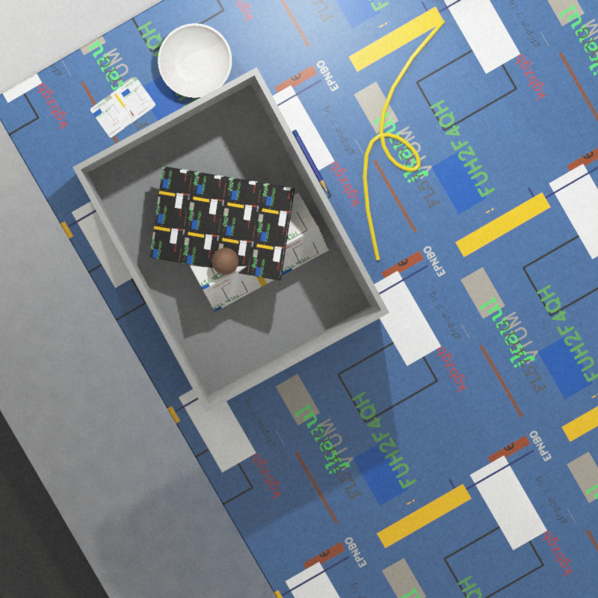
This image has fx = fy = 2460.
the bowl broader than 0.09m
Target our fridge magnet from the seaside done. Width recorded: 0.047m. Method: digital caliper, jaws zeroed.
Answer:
Yes
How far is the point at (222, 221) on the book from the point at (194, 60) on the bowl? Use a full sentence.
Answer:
A string stretched from the point at (222, 221) on the book to the point at (194, 60) on the bowl would measure 0.27m.
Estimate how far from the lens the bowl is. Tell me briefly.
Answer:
The distance between the lens and the bowl is 3.73m.
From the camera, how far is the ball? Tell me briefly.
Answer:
The camera sees the ball at a depth of 3.61m.
